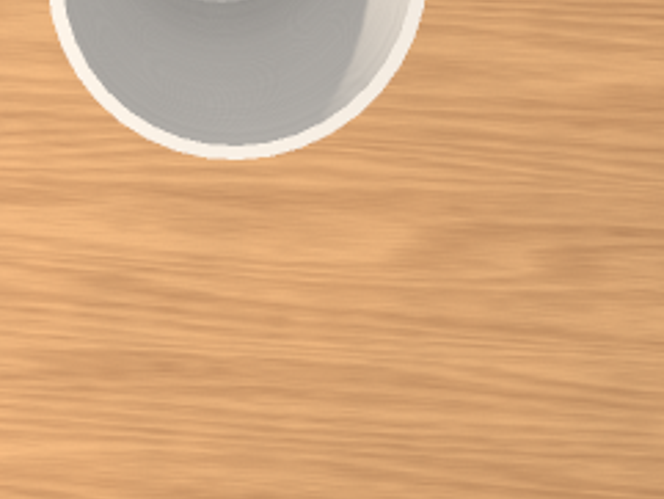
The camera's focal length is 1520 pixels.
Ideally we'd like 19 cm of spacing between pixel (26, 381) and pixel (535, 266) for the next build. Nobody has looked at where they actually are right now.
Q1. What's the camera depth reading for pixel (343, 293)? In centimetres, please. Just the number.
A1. 42.9

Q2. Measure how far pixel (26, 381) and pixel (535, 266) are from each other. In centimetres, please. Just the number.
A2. 14.7

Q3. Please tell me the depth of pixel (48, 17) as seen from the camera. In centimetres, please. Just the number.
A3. 39.1

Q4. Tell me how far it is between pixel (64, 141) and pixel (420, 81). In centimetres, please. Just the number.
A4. 9.6

